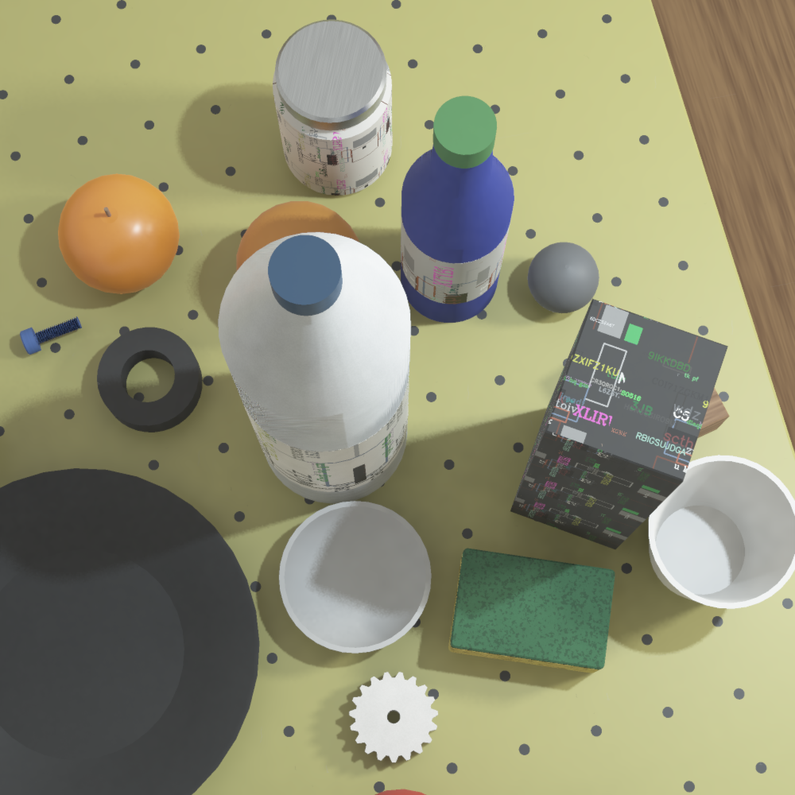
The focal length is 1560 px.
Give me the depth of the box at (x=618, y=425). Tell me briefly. Relative to the camera, the box at (x=618, y=425) sits at a depth of 708 mm.
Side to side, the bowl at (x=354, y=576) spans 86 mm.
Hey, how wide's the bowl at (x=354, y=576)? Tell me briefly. Width-wise, the bowl at (x=354, y=576) comes in at 86 mm.
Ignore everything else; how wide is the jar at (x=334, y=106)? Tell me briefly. Width-wise, the jar at (x=334, y=106) comes in at 65 mm.
